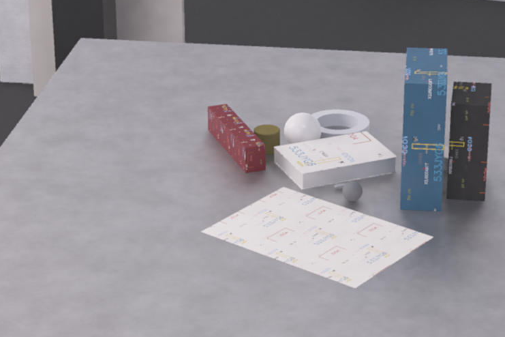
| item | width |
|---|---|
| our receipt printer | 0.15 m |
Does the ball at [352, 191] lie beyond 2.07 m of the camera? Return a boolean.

True

